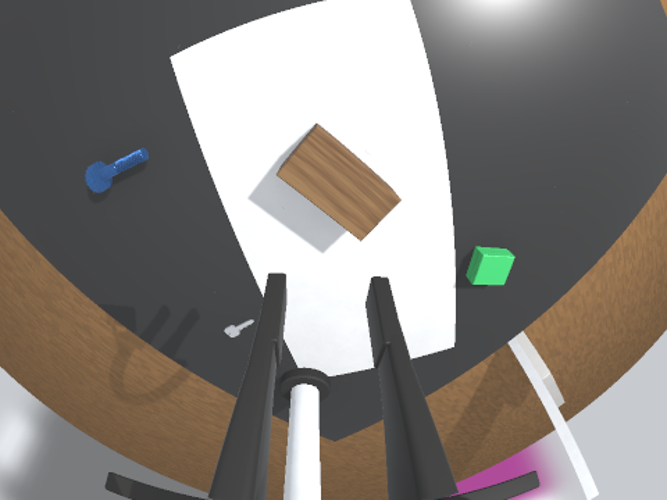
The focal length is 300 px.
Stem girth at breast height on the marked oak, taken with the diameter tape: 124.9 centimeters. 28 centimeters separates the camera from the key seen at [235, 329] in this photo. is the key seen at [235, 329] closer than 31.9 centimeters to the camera Yep.
